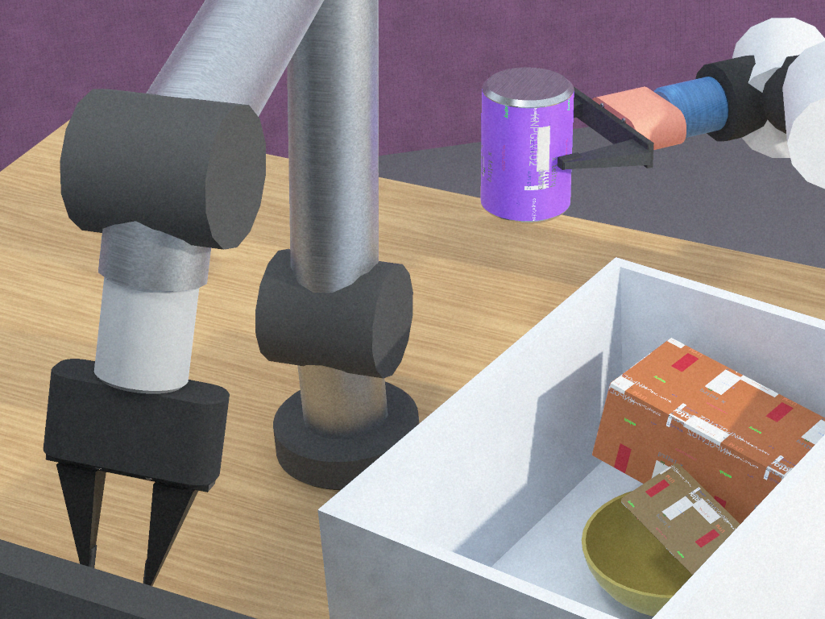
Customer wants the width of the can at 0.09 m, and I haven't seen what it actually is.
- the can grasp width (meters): 0.07
